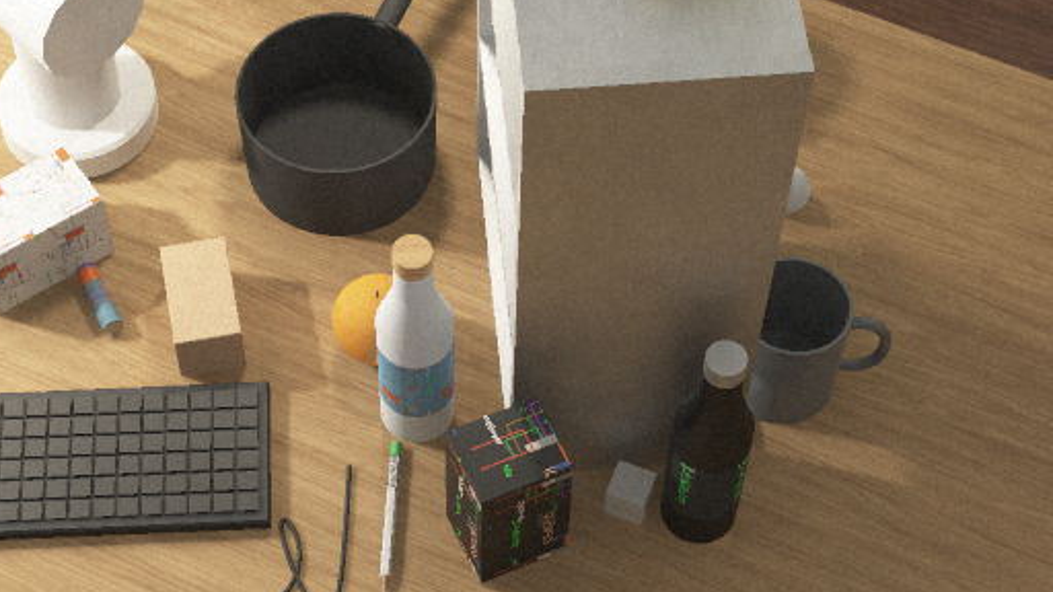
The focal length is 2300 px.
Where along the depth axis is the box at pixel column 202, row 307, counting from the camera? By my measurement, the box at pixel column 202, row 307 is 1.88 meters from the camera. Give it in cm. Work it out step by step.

Distance from the camera ≈ 188.0 cm (given)
No estimate is needed, so the answer is 188.0 cm.
